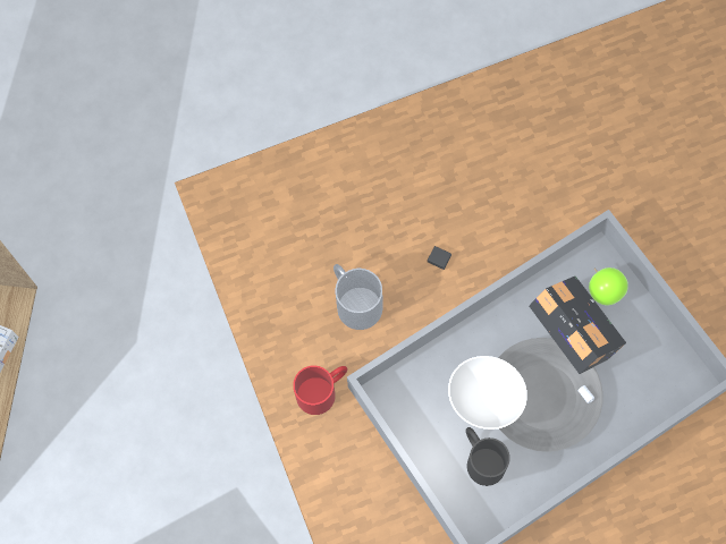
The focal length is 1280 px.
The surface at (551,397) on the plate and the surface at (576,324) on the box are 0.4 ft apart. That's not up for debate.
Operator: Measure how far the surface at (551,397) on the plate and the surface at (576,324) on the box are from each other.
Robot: 0.4 ft
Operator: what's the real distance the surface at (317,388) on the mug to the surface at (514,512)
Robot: 1.1 ft
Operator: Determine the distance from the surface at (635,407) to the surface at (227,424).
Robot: 2.8 ft
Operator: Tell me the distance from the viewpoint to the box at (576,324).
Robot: 6.2 ft
